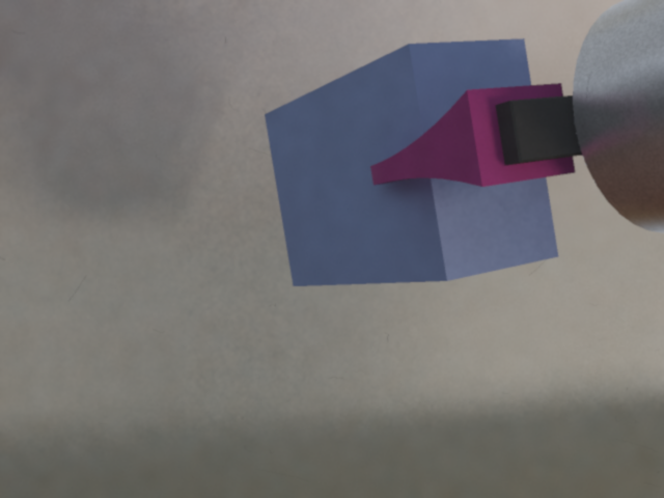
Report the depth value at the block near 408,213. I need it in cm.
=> 27.9 centimetres
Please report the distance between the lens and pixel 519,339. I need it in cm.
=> 63.1 centimetres
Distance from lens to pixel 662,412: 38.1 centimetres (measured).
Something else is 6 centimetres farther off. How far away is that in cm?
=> 44.1 centimetres
